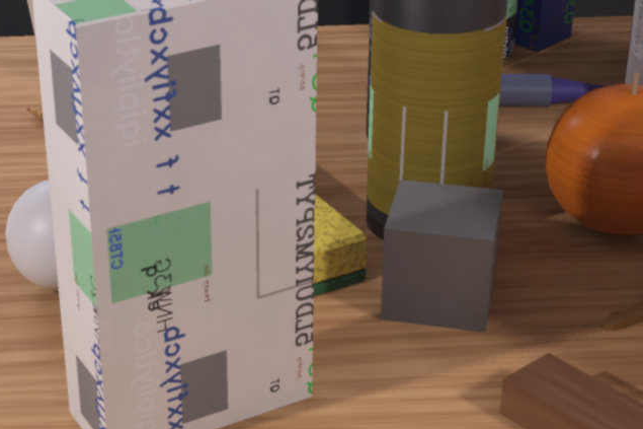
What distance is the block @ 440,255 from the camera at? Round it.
About 60 cm.
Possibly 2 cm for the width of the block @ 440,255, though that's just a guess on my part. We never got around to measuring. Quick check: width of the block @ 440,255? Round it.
About 5 cm.
